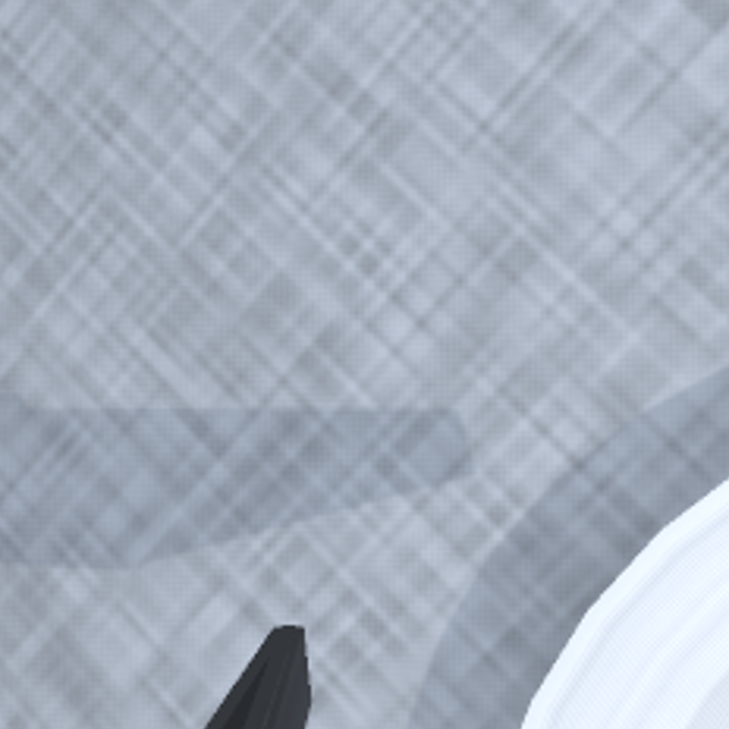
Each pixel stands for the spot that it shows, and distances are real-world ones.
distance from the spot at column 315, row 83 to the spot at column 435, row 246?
4.3 cm
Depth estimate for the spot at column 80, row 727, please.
23.9 cm
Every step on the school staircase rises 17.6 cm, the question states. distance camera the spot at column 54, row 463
24.2 cm
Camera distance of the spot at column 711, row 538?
17.3 cm
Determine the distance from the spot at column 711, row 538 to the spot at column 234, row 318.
11 cm
